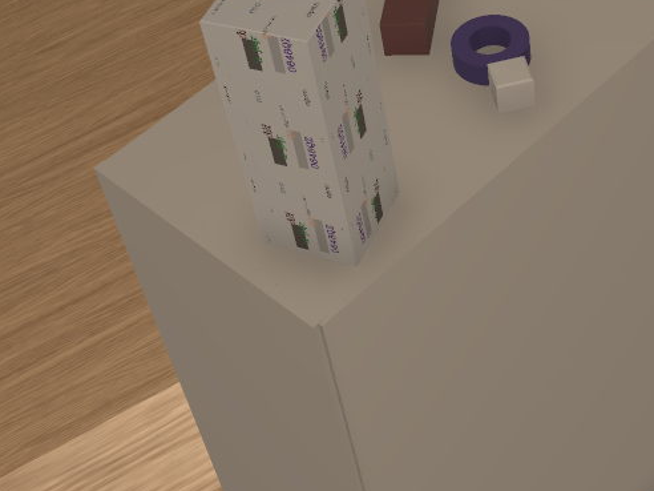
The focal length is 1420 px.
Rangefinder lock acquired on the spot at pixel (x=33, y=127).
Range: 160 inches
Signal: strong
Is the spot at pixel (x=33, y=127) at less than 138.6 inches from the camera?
nope
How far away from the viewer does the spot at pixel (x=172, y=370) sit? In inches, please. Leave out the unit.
133.7
